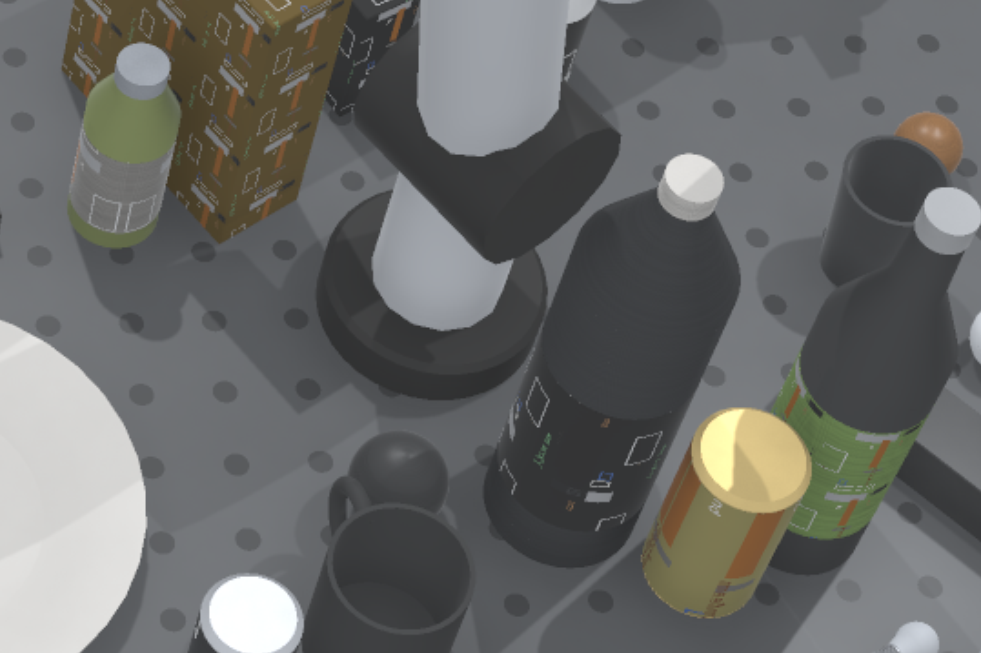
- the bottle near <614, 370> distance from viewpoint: 6.4 ft.
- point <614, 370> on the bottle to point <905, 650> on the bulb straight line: 0.9 ft.
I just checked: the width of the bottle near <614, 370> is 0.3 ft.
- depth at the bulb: 7.3 ft.
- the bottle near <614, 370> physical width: 0.3 ft.
